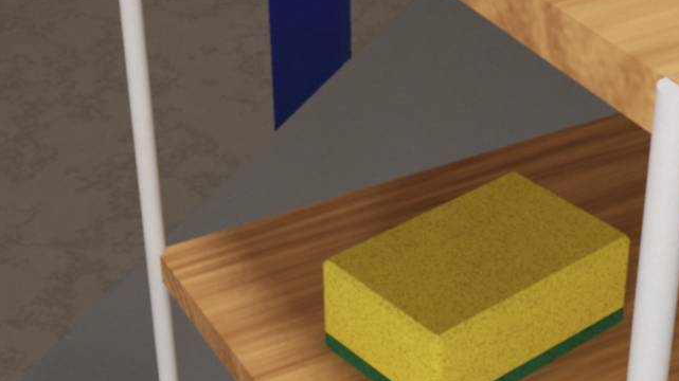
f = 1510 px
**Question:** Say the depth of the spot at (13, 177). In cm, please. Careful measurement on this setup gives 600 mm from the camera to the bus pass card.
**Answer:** 295 cm.

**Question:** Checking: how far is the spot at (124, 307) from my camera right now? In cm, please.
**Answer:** 99.8 cm.

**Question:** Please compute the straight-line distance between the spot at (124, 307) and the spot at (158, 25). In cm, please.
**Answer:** 257.1 cm.

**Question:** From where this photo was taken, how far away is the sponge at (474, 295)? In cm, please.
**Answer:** 53.4 cm.

